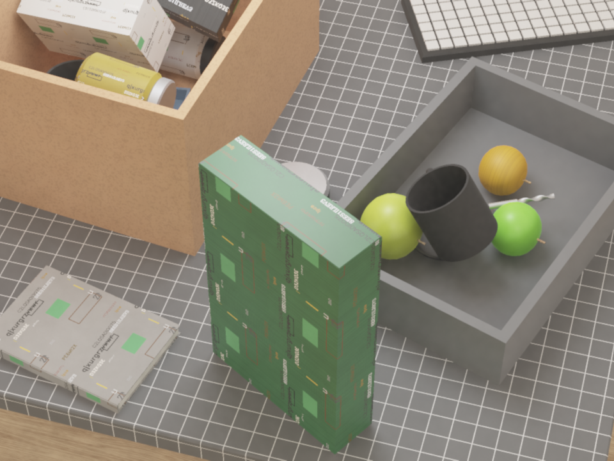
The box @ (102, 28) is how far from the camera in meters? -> 1.69
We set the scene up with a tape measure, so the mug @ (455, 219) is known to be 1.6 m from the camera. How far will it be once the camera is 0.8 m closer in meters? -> 0.8
